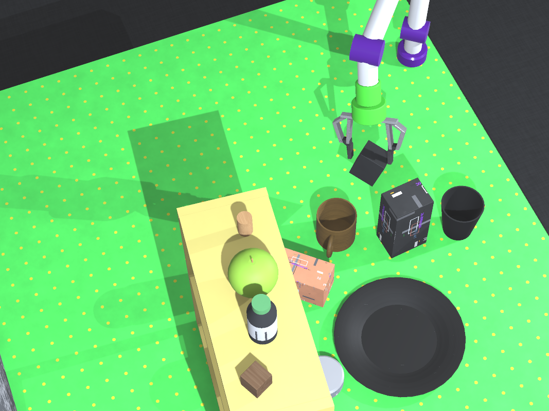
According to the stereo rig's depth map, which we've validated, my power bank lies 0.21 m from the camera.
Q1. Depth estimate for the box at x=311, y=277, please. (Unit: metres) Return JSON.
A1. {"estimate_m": 2.36}

